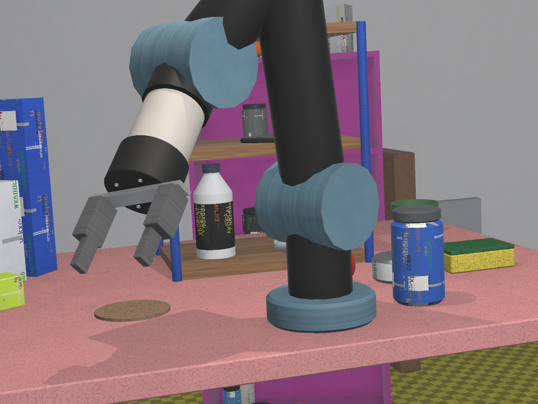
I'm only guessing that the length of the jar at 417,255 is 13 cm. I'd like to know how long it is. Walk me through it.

Distance: about 120.5 cm
Edge pixels: (416, 205), (419, 306)
Span in pixels = sqrt((419 - 416)^2 + (306 - 205)^2) = 101 px
Focal length: about 930 px
Physical span = distance * span in pixels / focal length = 120.5 * 101 / 930 = 13.1 cm
